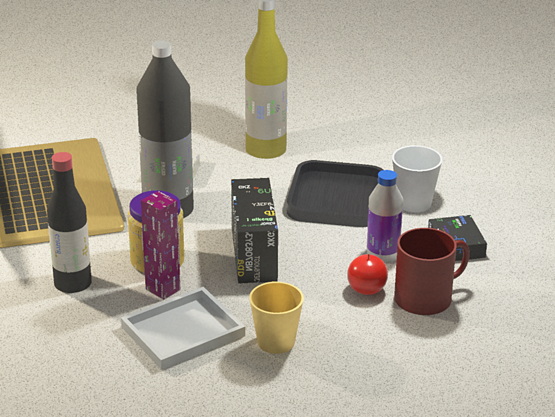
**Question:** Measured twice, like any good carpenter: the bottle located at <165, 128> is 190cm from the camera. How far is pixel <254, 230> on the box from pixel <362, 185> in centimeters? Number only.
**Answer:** 30

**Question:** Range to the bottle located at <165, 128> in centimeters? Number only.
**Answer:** 190

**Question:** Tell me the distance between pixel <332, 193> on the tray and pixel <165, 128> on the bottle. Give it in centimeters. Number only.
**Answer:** 29

